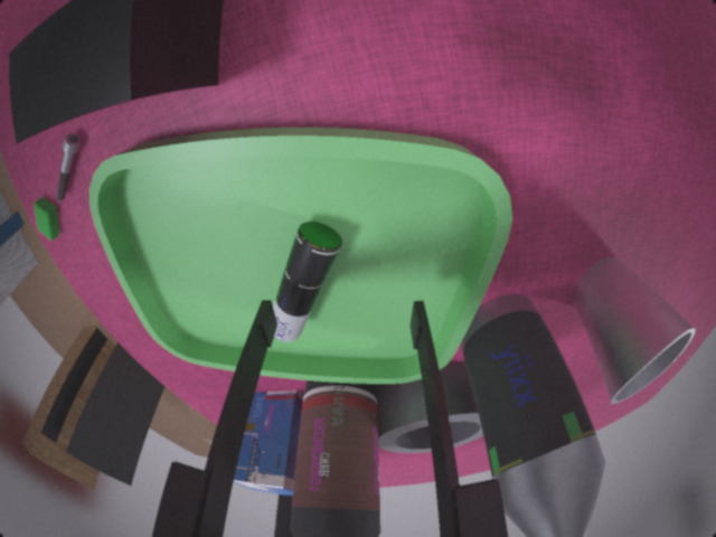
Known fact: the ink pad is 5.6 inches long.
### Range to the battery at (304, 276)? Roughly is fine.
I'd say 5 inches.

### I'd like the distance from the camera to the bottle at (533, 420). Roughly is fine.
Somewhere near 4 inches.

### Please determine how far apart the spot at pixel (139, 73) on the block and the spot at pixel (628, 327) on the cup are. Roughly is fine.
Around 9 inches.

